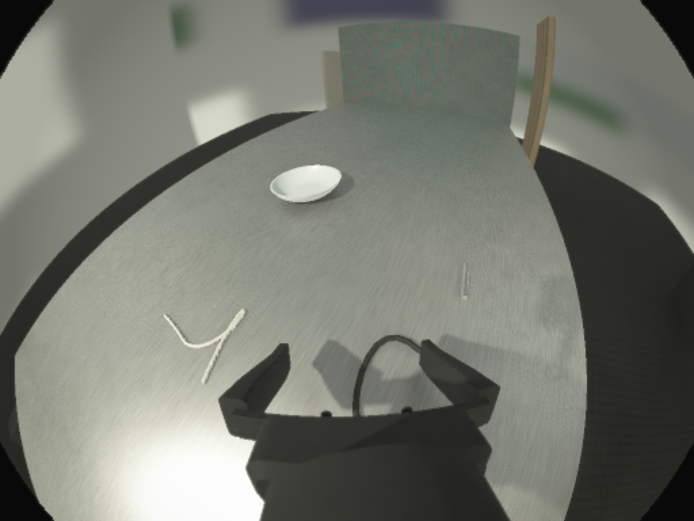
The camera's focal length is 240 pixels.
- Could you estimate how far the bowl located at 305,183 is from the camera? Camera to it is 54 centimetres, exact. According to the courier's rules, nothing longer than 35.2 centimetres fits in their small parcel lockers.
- 54 centimetres
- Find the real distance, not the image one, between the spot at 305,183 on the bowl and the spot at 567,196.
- approximately 342 centimetres
